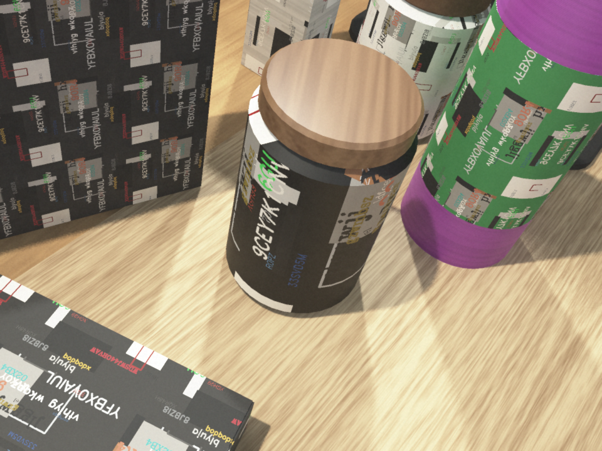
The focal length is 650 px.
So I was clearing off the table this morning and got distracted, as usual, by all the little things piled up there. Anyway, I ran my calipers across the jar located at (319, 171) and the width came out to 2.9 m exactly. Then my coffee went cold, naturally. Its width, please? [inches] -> Roughly 2.9 inches. The 2.9 m figure must have the wrong number or unit.
